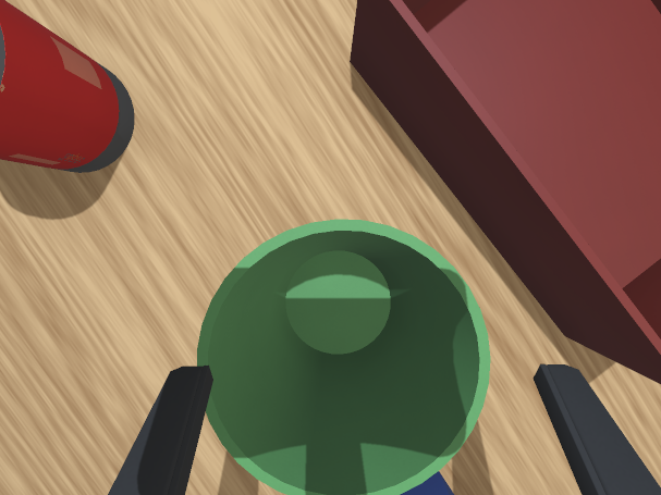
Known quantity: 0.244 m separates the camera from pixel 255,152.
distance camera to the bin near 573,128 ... 0.24 m
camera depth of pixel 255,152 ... 0.244 m
